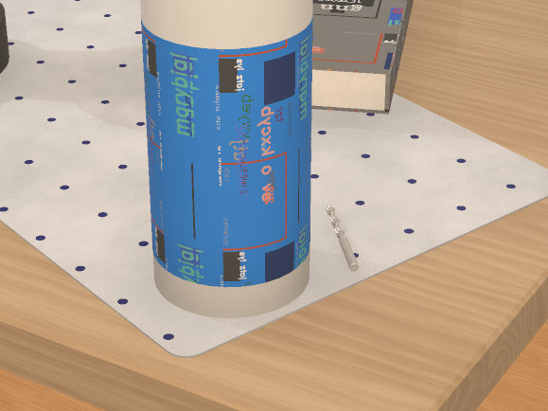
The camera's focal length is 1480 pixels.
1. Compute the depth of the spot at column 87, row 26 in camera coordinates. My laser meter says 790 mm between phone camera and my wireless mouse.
Close to 866 mm.
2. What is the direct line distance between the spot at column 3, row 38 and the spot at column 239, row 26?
Estimated: 292 mm.
